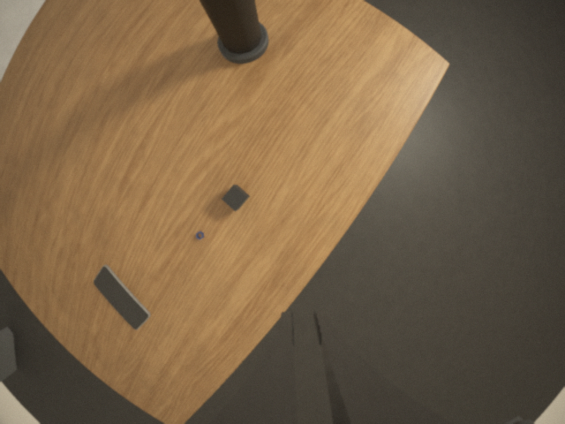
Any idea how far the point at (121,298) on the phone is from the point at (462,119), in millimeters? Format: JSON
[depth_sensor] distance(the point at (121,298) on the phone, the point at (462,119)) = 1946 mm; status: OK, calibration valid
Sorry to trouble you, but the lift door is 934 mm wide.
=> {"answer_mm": 1946}
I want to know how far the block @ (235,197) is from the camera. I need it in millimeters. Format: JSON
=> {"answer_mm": 511}
